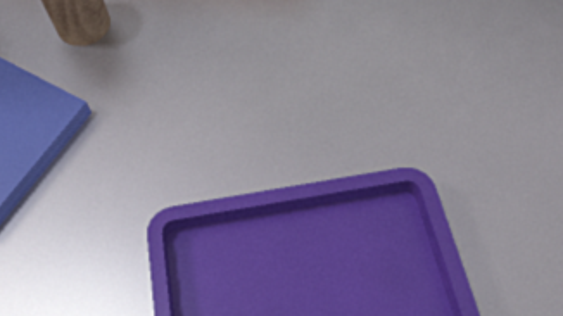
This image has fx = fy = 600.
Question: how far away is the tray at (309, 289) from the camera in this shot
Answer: Around 229 millimeters.

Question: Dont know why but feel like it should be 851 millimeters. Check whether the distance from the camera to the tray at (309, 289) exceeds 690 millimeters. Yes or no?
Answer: no

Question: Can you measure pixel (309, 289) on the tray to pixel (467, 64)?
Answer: Approximately 130 millimeters.

